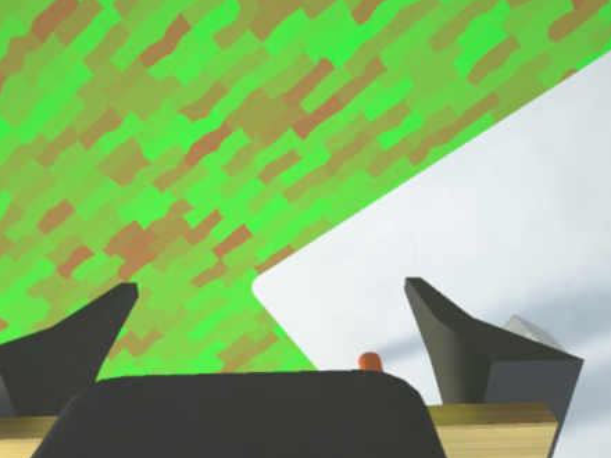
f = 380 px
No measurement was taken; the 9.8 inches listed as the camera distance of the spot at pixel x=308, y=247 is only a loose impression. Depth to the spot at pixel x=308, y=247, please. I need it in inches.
11.3 inches
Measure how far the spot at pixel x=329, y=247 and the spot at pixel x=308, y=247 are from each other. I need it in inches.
0.6 inches
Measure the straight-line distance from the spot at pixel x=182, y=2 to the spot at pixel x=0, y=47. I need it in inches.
4.7 inches
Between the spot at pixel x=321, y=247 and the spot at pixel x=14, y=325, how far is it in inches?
10.2 inches
